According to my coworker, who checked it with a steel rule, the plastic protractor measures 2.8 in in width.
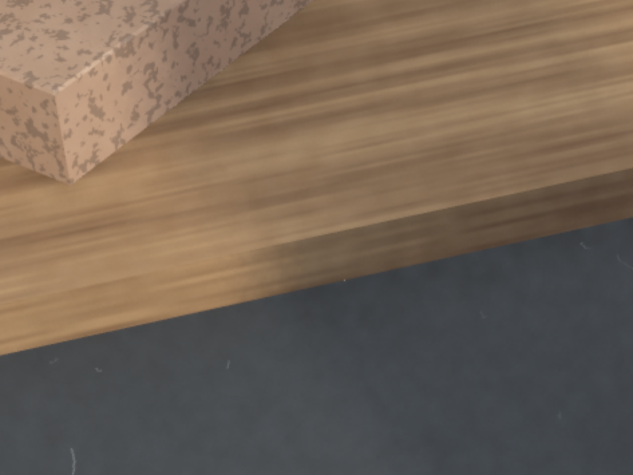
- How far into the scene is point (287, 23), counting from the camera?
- approx. 35.8 in
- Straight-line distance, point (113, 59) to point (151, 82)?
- approx. 0.8 in
